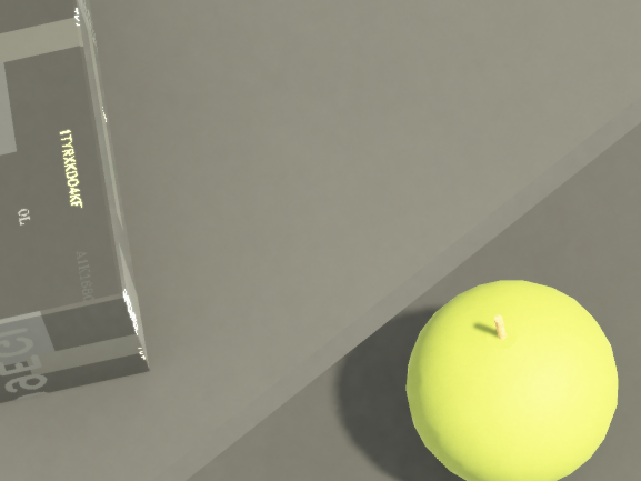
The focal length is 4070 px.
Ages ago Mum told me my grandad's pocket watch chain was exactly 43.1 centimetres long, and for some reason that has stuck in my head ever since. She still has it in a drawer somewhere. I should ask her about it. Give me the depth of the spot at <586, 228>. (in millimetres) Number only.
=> 1293
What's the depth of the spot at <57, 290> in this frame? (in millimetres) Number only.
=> 958
